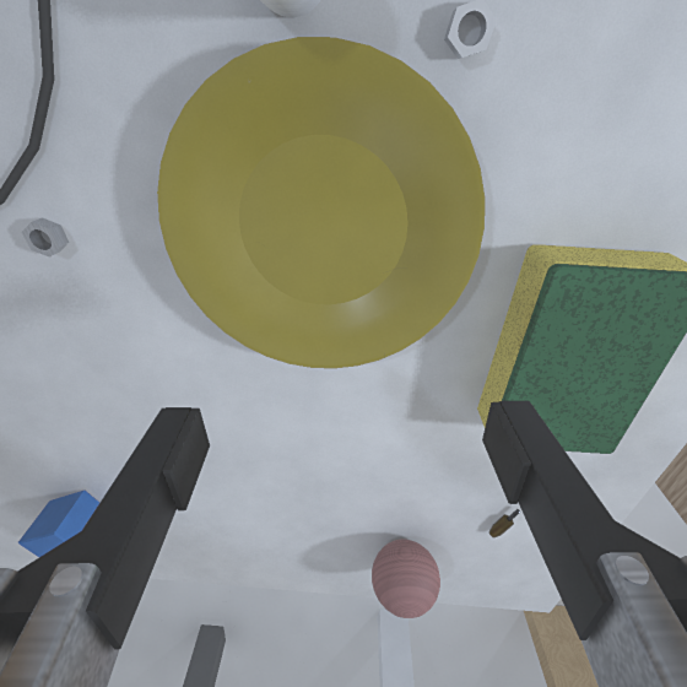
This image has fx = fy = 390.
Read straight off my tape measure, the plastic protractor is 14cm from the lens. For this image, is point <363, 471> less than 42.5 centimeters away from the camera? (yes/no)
Yes.
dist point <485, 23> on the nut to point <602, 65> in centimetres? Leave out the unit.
5.4
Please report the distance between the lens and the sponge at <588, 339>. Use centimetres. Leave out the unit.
19.3
